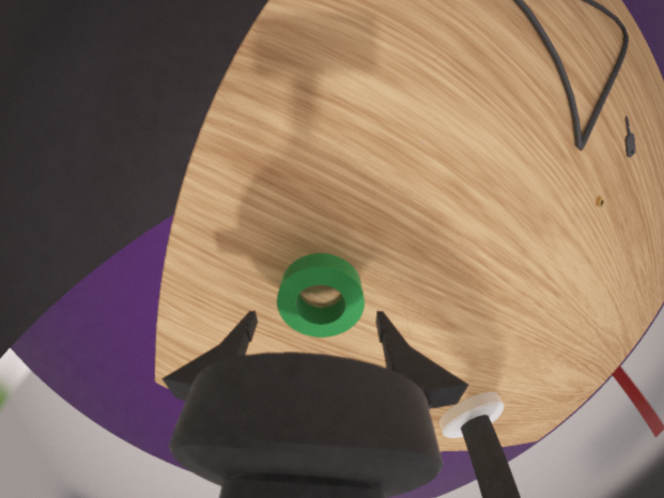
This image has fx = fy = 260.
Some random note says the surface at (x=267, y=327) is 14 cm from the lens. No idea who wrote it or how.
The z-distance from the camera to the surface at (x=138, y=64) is 21.1 cm.
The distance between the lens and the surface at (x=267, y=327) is 19.6 cm.
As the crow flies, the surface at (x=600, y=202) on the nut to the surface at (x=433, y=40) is 20.7 cm.
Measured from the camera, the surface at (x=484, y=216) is 15.9 cm away.
